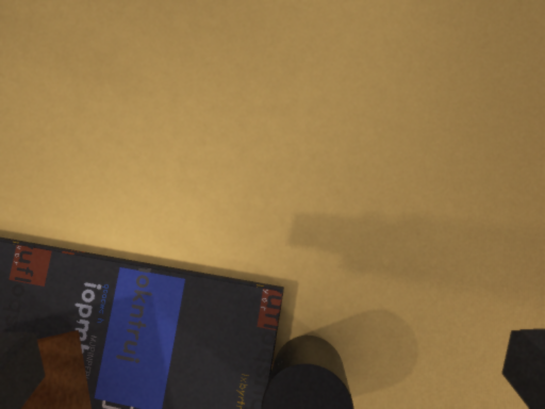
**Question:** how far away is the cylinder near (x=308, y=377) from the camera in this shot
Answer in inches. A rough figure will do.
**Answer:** 5 inches

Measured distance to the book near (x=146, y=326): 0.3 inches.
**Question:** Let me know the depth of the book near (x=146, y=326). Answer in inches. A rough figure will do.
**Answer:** About 6 inches, going by the photo. Is 0.3 inches a typo?

